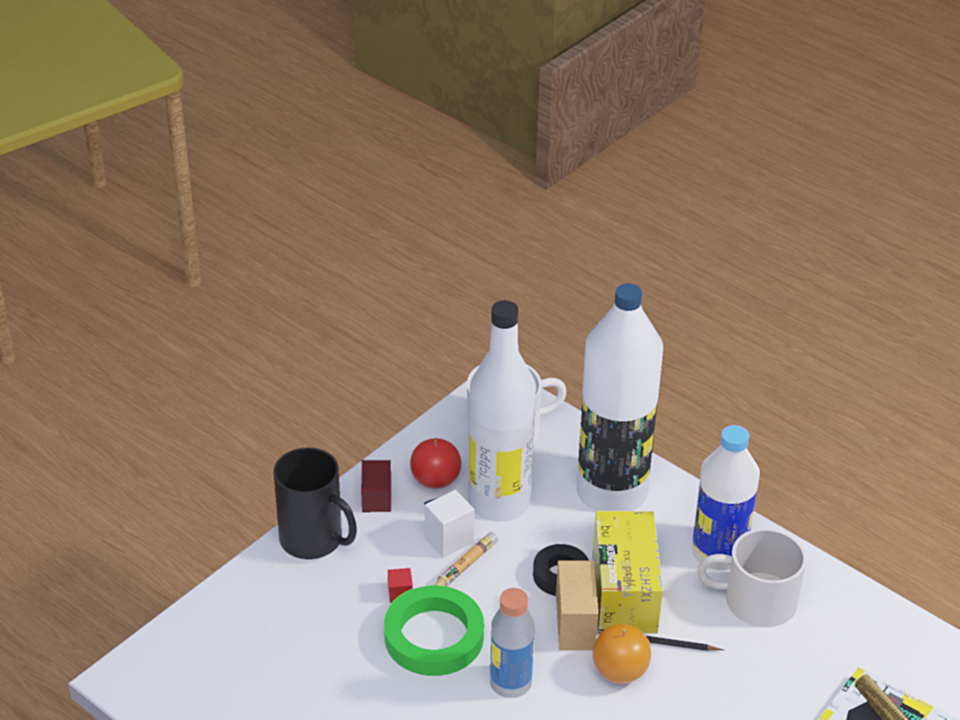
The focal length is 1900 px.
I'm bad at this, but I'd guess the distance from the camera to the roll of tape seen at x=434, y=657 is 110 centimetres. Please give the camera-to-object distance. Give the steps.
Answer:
Actual span ≈ 11.1 cm
Opposite edges: (384, 630), (484, 630)
Span in pixels = 484 − 384 = 100 px
Depth = focal length × actual span ÷ span in pixels = 1900 × 11.1 ÷ 100 = 210.9 cm
